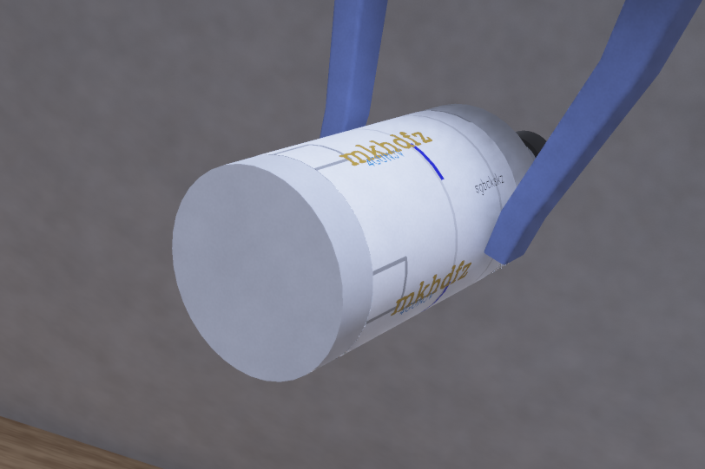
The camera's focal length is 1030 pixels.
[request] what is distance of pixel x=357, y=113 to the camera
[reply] It's 386 mm away.
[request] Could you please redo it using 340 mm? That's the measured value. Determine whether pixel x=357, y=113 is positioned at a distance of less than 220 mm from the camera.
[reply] no
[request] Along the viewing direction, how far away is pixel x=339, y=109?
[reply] The camera is 337 mm from pixel x=339, y=109.
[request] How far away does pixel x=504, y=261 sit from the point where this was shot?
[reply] The camera is 314 mm from pixel x=504, y=261.
